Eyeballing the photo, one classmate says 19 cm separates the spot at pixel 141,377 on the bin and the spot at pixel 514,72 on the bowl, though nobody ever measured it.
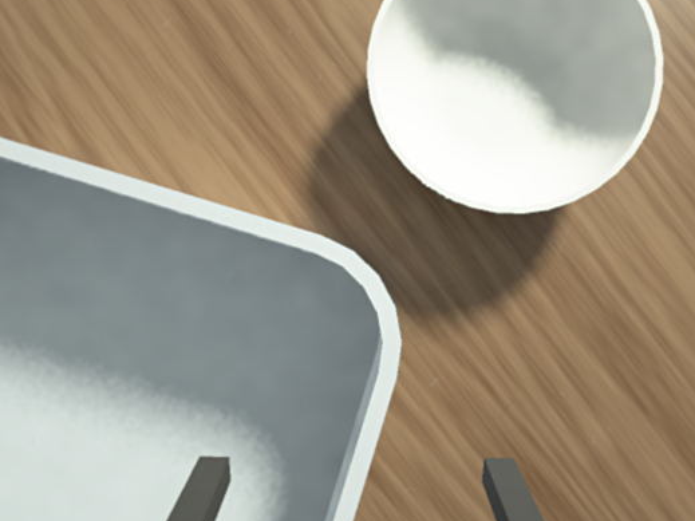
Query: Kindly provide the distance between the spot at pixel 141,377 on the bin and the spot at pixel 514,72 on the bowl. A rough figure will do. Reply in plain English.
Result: Just about 26 cm.
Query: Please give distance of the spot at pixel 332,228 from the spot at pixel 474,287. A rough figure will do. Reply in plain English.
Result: About 8 cm.
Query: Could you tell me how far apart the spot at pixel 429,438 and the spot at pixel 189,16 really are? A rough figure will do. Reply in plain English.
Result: It's about 26 cm.
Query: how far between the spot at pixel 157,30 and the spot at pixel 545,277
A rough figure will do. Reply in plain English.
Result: Close to 25 cm.
